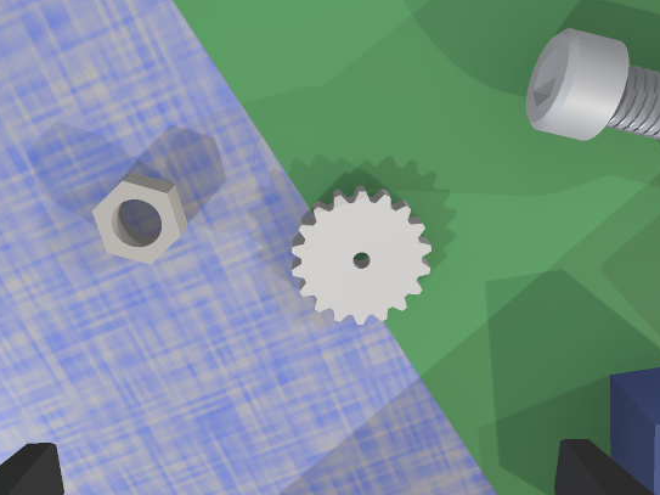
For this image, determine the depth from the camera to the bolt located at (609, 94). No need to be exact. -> 0.18 m
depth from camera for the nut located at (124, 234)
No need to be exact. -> 0.21 m
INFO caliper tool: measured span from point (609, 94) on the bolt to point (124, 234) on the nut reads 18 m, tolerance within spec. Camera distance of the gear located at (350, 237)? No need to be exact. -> 0.22 m
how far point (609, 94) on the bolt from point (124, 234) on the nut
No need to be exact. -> That 18 m doesn't fit this picture. I'd estimate 0.16 m.
